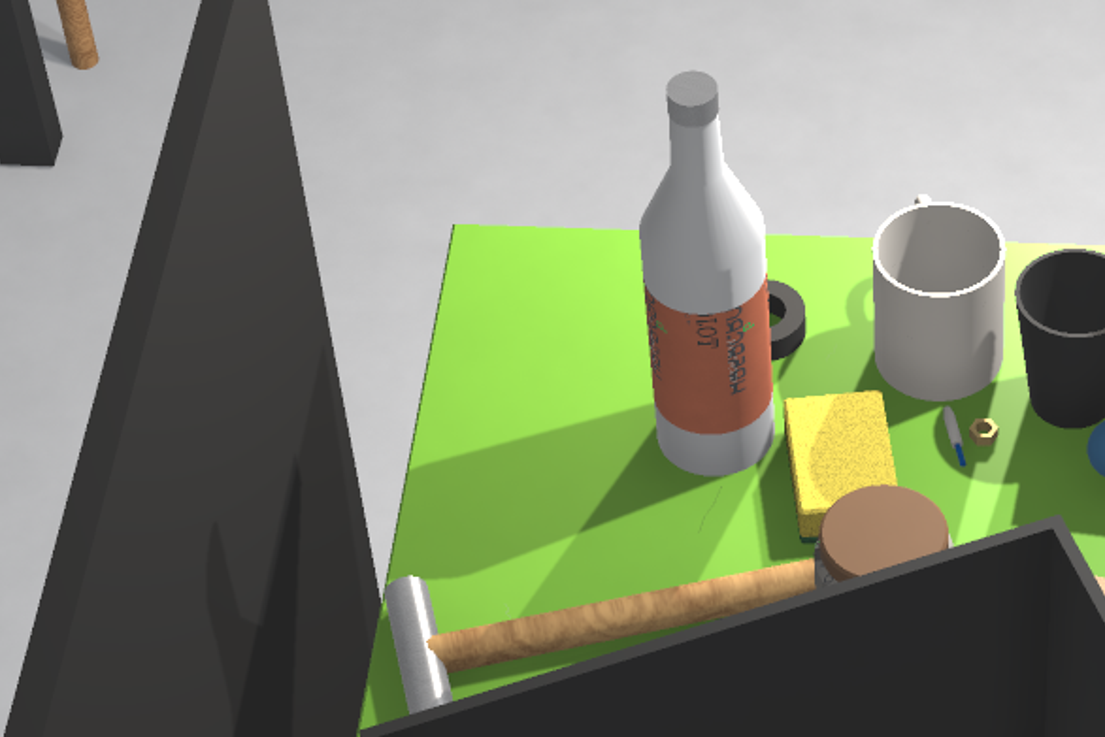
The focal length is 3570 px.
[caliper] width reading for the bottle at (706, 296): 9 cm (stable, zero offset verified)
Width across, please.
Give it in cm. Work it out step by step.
True size ≈ 9.0 cm (your figure)
There's nothing to calculate: the width is 9.0 cm.
